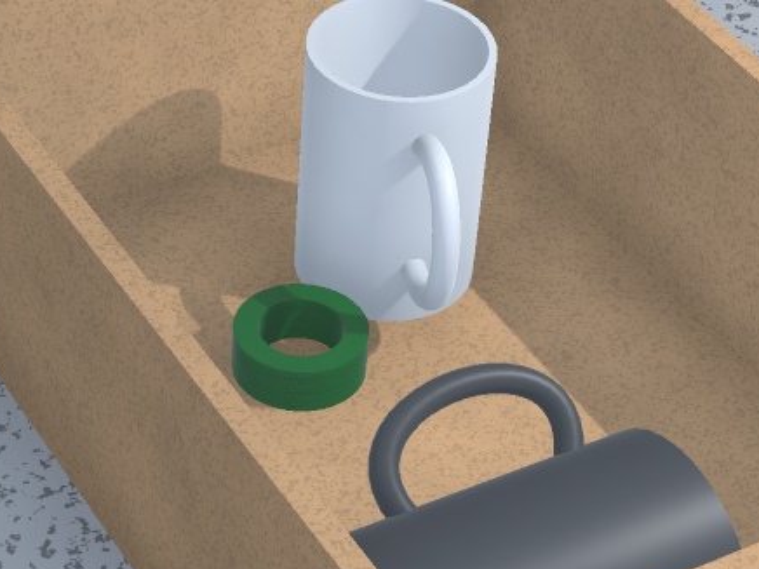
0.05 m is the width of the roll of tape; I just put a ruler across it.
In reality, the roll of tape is 0.05 m wide.
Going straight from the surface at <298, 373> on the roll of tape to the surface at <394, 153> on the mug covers 0.09 m.
